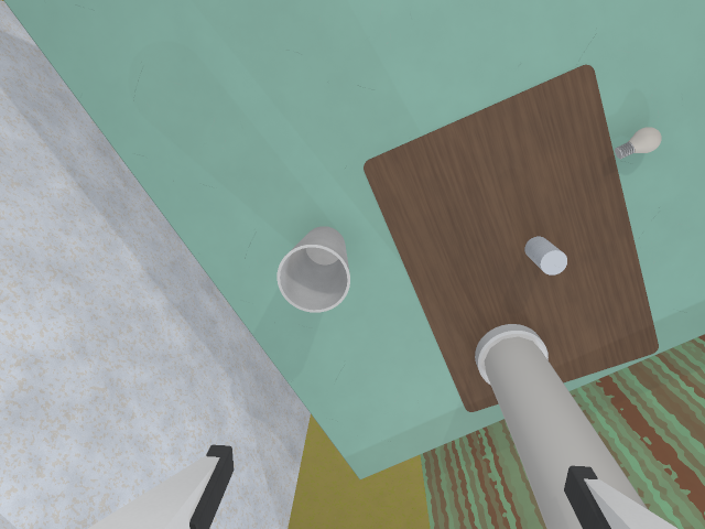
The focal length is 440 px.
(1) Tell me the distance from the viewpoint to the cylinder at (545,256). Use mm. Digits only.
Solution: 476
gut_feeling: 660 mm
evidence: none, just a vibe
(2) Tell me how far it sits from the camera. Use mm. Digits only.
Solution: 476
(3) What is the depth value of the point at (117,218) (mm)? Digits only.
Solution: 673
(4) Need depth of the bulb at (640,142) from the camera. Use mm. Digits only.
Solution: 459
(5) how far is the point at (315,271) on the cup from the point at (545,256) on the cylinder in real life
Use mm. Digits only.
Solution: 261
